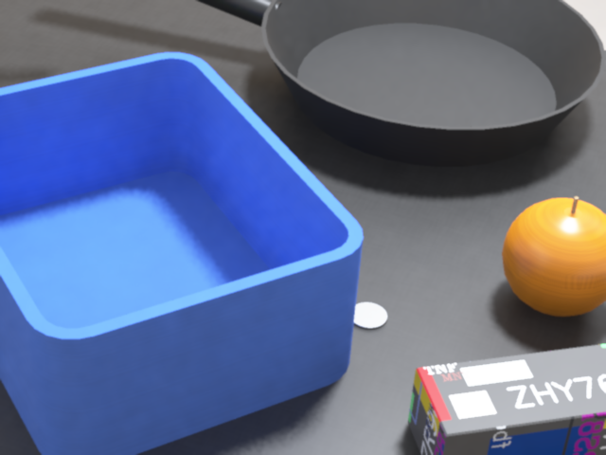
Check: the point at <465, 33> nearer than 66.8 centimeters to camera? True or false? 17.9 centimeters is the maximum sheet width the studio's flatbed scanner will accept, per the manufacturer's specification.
false
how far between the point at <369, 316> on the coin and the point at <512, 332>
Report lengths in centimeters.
about 8.1 centimeters
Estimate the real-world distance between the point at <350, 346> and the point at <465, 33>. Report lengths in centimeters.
about 38.4 centimeters
